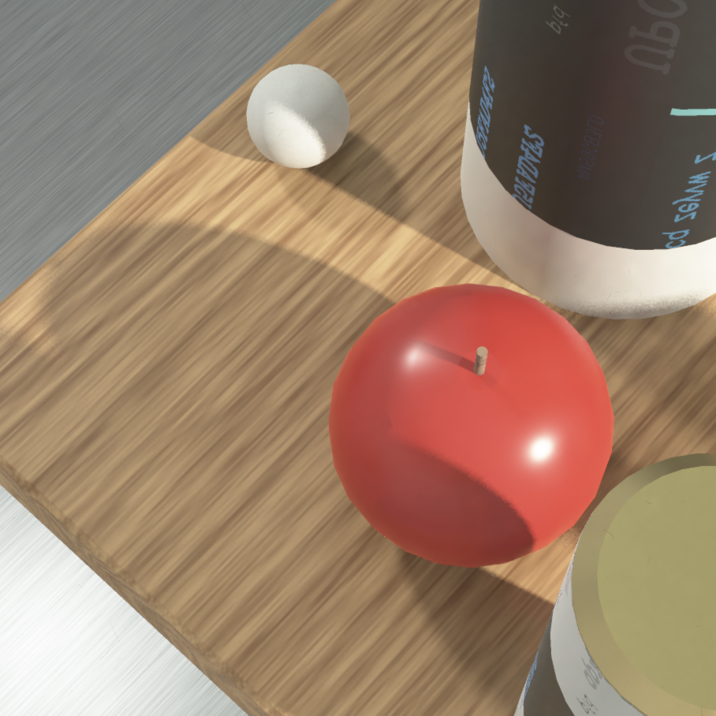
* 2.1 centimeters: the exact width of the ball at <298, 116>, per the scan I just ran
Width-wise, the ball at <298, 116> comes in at 2.1 centimeters.
